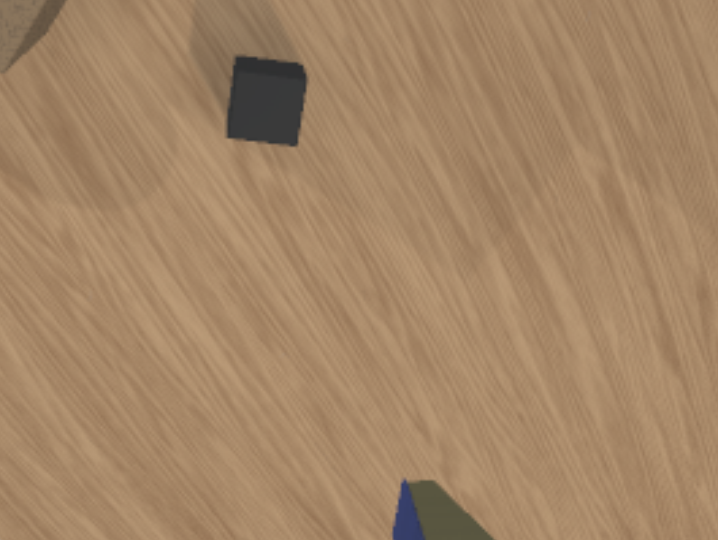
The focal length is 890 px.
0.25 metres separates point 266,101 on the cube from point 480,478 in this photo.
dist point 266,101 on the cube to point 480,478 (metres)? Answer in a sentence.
It comes to 0.25 metres.
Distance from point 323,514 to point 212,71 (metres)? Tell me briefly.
Straight line: 0.25 metres.
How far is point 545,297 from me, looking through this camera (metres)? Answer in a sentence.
The depth is 0.438 metres.
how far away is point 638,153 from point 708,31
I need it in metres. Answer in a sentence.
It comes to 0.068 metres.
